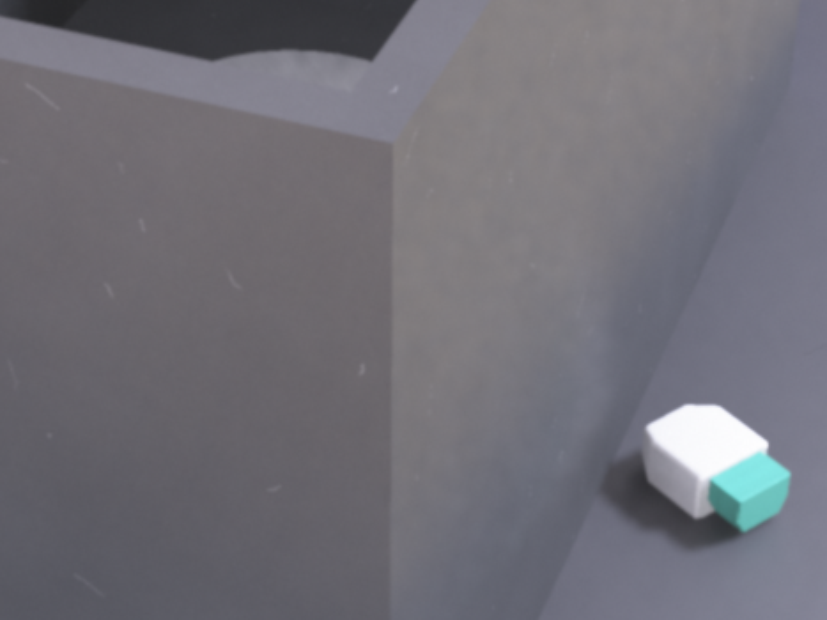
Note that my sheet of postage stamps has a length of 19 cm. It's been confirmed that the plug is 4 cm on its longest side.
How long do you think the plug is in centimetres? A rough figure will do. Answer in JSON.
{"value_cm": 4}
